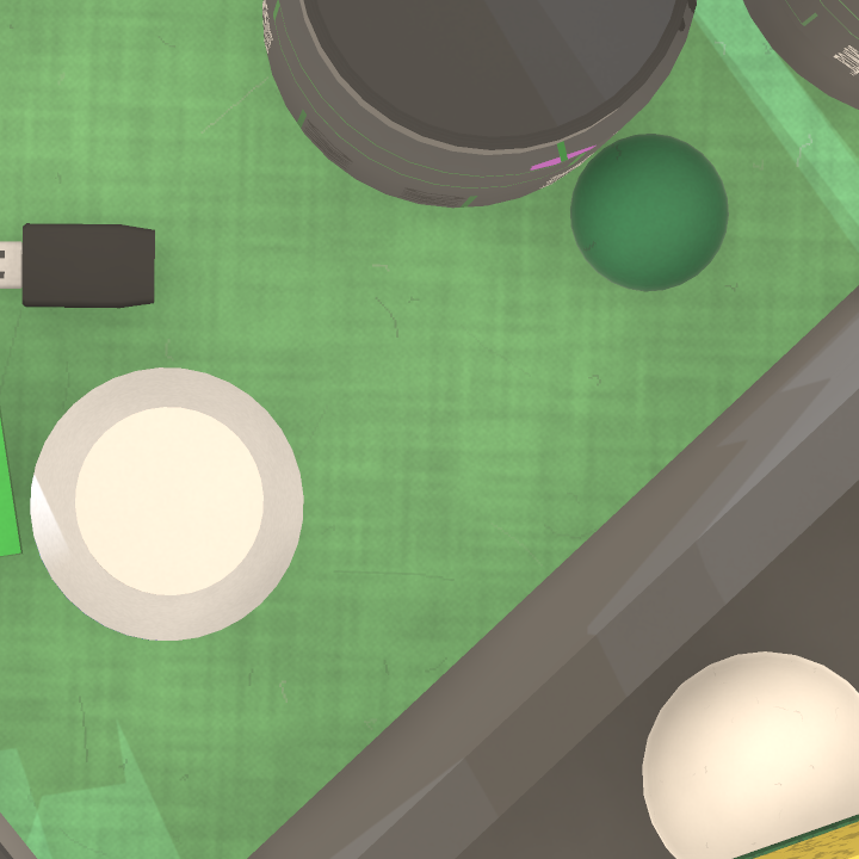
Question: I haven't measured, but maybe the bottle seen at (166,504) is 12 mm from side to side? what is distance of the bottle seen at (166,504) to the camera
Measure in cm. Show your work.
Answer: Physical size ≈ 4.4 cm
Endpoints: (31, 504), (302, 504)
Apparent size = 302 − 31 = 271 px
Focal length ≈ 6140 px
Distance from the camera = focal length × physical size ÷ apparent size = 6140 × 4.4 ÷ 271 = 99.7 cm
